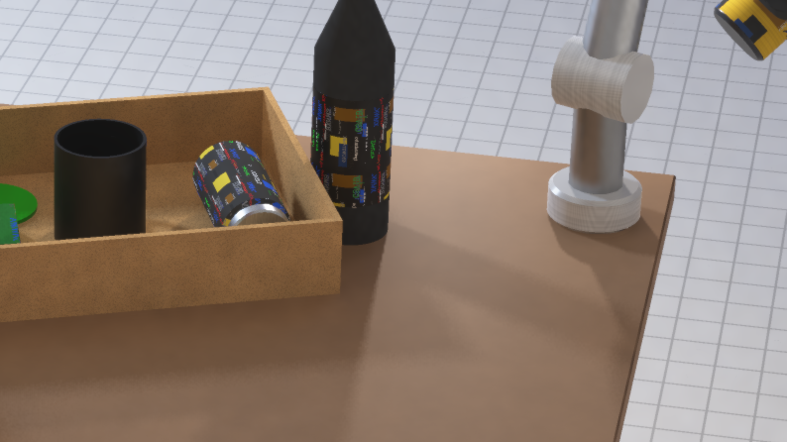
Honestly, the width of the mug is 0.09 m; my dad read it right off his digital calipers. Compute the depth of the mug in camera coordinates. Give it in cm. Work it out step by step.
Real size ~ 9.0 cm (your figure)
Opposite edges: (54, 179), (145, 179)
Apparent size = 145 - 54 = 91 px
Focal length ~ 3630 px
Depth = focal length * real size / apparent size = 3630 * 9.0 / 91 = 359.0 cm
